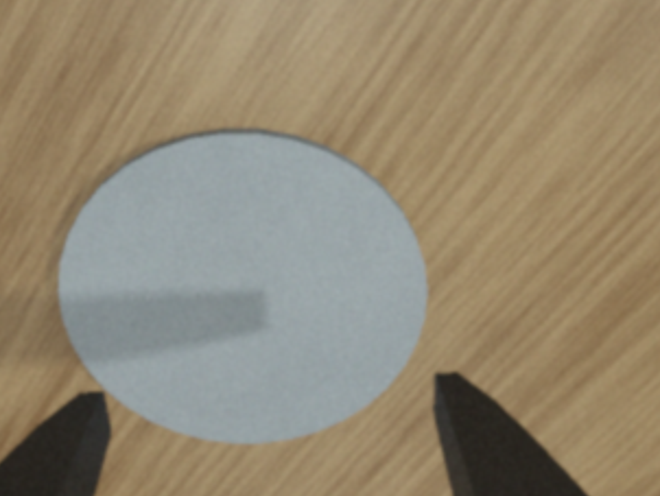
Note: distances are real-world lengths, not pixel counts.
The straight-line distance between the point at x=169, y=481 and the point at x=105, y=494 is 2 centimeters.
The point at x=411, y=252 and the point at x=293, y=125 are 4.4 centimeters apart.
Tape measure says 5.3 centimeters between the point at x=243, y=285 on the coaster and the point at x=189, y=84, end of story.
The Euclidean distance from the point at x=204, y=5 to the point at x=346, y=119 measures 4.1 centimeters.
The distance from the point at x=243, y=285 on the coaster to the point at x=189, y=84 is 5.3 centimeters.
